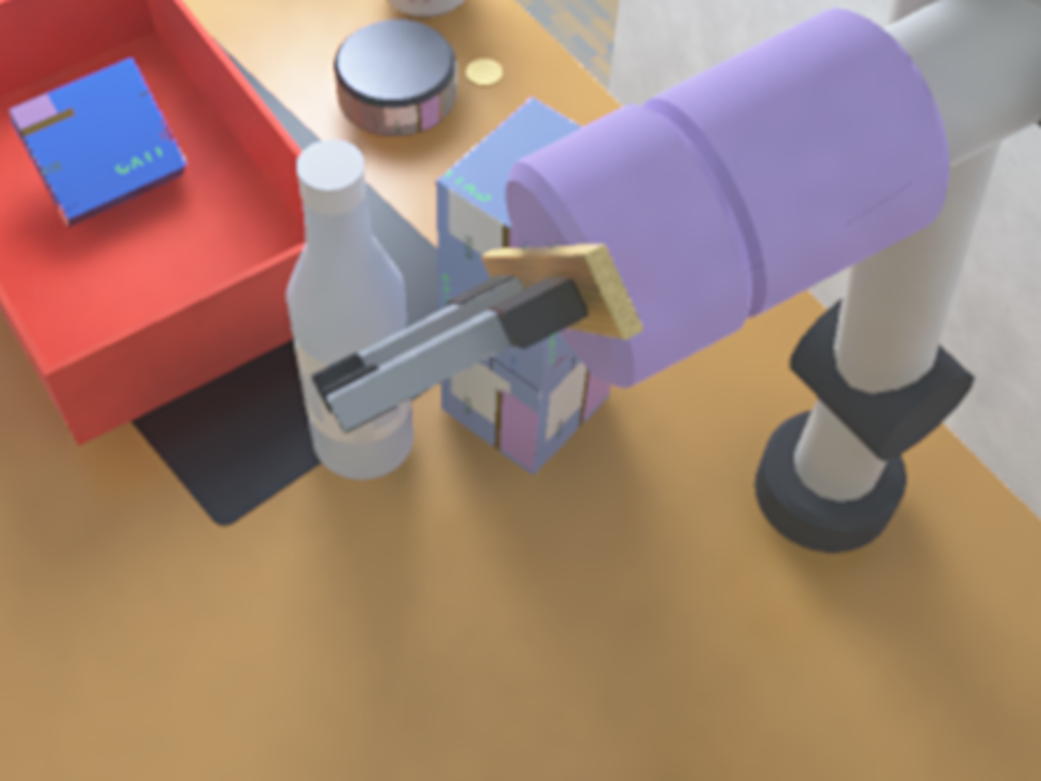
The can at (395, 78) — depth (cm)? 90.2 centimeters
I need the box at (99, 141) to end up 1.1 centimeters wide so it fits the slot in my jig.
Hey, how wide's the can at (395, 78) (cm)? 8.1 centimeters
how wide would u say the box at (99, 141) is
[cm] 8.7 centimeters
